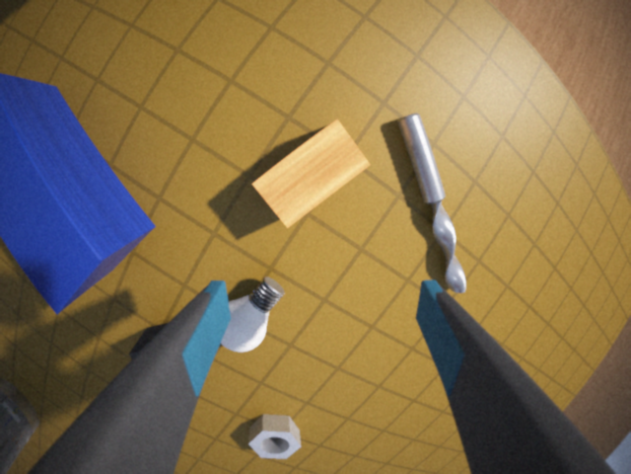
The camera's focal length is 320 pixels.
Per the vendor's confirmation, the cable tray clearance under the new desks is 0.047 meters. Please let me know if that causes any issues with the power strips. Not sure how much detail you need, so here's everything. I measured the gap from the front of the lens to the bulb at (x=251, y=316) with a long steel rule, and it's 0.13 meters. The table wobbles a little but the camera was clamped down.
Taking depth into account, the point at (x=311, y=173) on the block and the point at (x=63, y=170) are 0.094 meters apart.
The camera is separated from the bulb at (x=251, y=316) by 0.13 meters.
